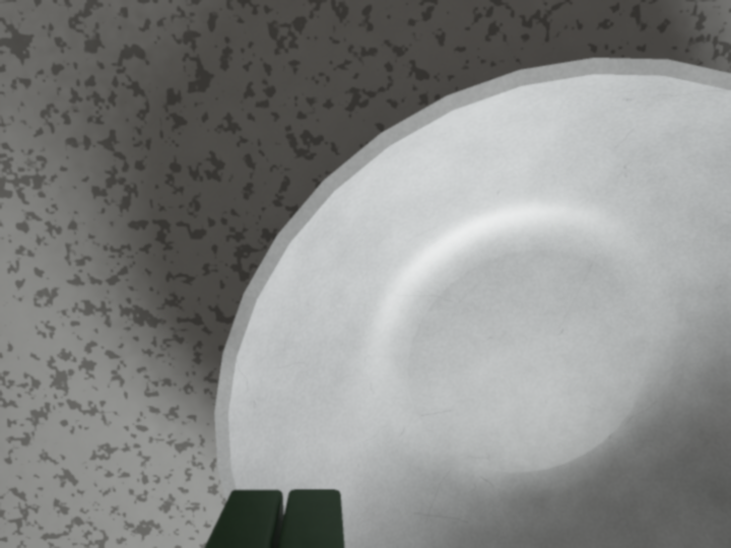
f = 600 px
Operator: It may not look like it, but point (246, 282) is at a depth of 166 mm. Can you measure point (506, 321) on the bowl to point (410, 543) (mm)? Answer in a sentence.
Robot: It comes to 70 mm.
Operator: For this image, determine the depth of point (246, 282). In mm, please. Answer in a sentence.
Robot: That's 166 mm.
